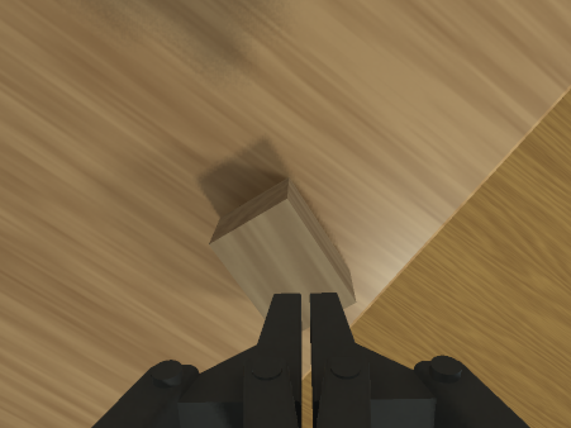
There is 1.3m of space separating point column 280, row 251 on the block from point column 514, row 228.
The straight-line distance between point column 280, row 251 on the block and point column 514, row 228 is 1.3m.
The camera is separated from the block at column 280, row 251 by 0.2m.
